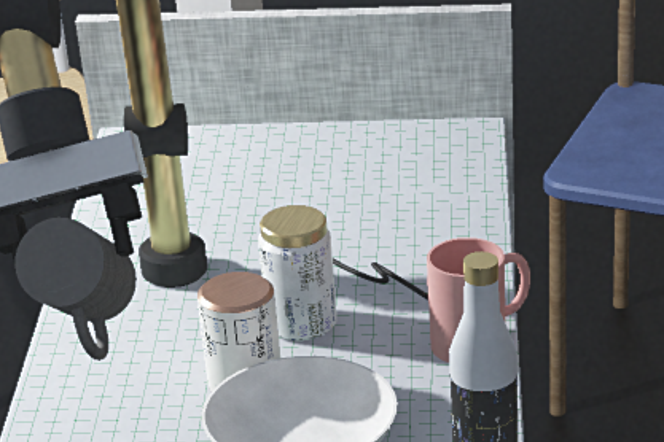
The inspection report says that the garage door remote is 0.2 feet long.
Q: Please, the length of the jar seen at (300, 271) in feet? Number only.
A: 0.5
